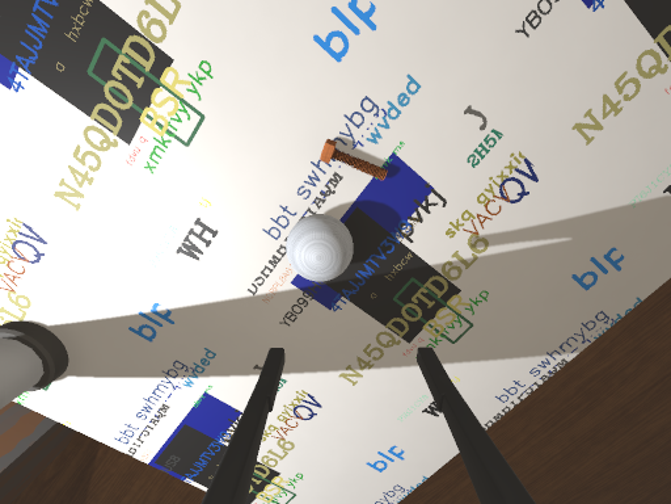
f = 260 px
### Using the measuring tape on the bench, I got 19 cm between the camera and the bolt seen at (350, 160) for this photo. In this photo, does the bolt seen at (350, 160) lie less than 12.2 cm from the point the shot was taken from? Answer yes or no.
No.

